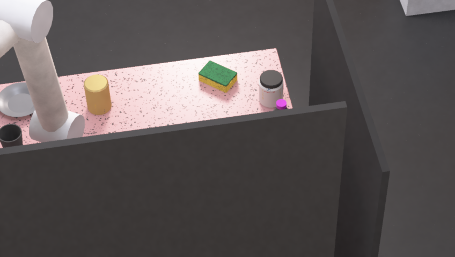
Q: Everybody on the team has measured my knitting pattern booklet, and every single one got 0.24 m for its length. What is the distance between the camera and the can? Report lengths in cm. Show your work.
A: Physical size: about 12.6 cm
Edges: (94, 74), (100, 114)
Apparent size = sqrt((100 - 94)^2 + (114 - 74)^2) = 40 px
Focal length: about 1130 px
Depth = focal length * physical size / apparent size = 1130 * 12.6 / 40 = 355.9 cm
